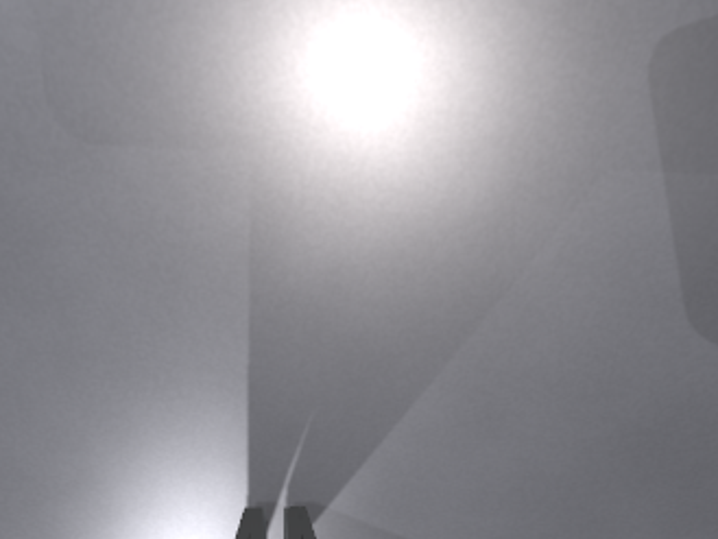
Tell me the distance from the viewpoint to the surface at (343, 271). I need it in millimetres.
101 millimetres

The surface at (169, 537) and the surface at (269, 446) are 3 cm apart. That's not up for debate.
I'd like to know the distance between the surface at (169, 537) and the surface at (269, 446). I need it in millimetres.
30 millimetres

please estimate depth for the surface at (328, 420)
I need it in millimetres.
121 millimetres

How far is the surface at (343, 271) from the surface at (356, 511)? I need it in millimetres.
49 millimetres

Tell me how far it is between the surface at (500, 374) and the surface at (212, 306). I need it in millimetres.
48 millimetres

